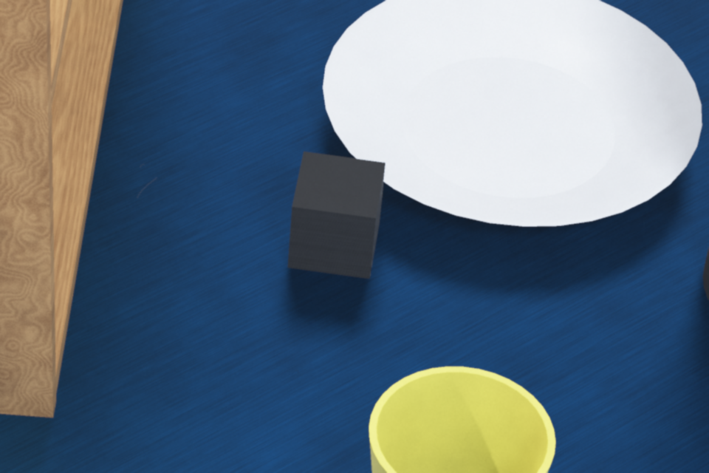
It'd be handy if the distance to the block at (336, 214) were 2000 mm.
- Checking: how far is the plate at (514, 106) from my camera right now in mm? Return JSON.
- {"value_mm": 1344}
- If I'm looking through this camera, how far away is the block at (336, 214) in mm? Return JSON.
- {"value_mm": 1222}
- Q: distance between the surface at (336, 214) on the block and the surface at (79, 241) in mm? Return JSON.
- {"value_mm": 126}
